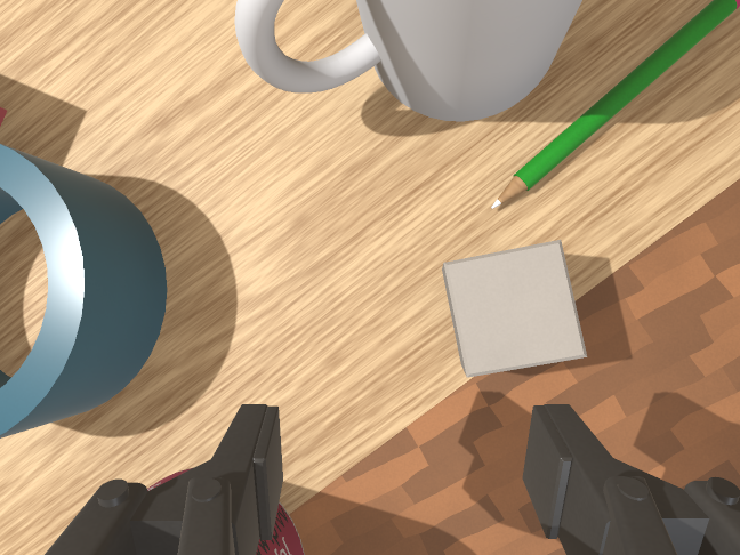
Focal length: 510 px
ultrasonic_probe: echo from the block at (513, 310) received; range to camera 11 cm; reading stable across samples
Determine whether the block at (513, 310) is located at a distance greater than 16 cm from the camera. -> No.
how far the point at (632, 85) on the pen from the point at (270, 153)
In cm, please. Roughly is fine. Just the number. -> 10
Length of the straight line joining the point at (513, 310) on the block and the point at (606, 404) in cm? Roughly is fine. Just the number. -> 4
